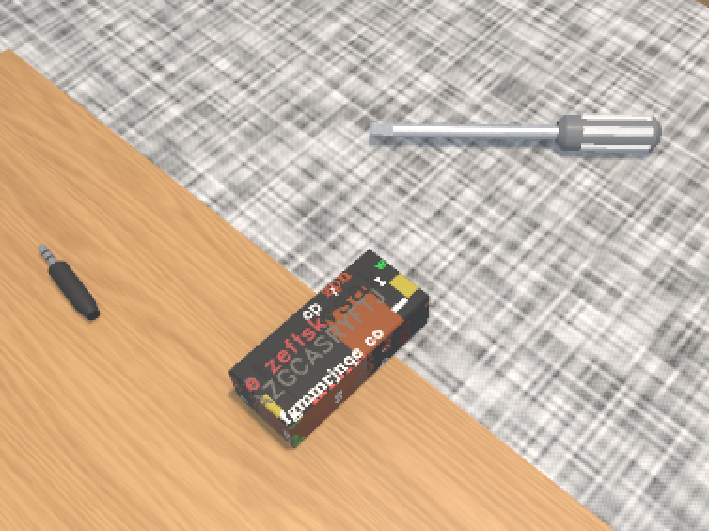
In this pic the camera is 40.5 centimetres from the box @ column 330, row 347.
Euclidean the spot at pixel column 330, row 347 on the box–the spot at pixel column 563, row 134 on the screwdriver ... 21 centimetres
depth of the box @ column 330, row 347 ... 40.5 centimetres
